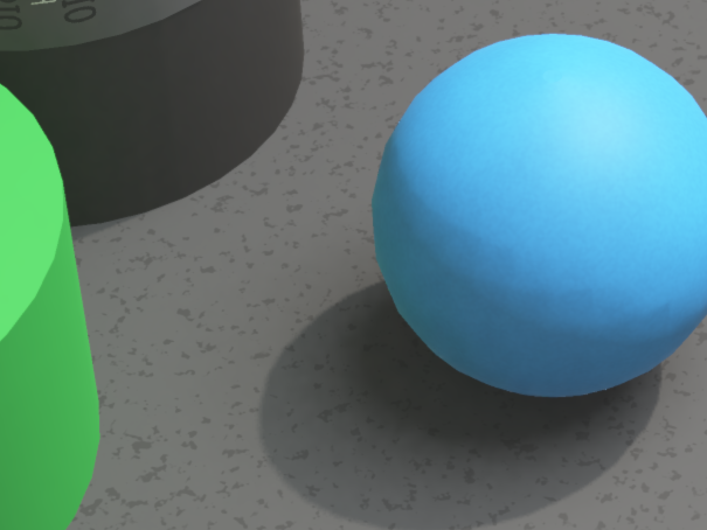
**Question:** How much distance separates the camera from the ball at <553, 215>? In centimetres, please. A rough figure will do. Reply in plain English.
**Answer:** In camera coordinates, the ball at <553, 215> has a depth of 41cm.

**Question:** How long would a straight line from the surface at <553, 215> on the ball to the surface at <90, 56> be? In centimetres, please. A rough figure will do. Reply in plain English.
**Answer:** A straight line from the surface at <553, 215> on the ball to the surface at <90, 56> would be 9cm long.

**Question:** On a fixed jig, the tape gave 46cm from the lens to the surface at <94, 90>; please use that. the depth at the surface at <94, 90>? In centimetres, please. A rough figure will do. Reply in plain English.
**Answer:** The z-distance from the camera to the surface at <94, 90> is 46cm.

